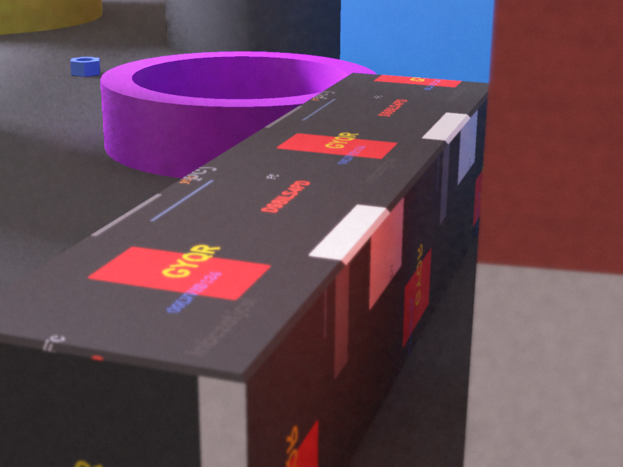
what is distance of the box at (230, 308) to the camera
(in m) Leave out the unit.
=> 0.137
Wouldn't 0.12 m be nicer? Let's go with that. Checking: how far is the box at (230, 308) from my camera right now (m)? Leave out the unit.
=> 0.137
